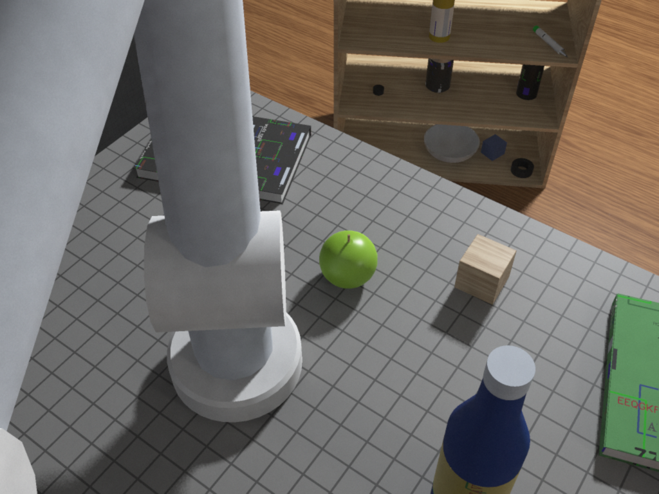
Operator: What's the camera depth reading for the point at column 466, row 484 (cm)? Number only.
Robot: 54
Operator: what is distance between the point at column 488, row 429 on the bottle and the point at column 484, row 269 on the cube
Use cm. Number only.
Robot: 28.2
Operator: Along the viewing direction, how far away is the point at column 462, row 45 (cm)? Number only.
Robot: 166.6
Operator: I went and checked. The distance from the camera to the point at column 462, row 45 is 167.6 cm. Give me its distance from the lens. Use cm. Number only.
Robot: 167.6
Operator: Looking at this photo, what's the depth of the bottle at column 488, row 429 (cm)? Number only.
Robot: 50.2
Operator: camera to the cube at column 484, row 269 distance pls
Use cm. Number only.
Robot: 76.2
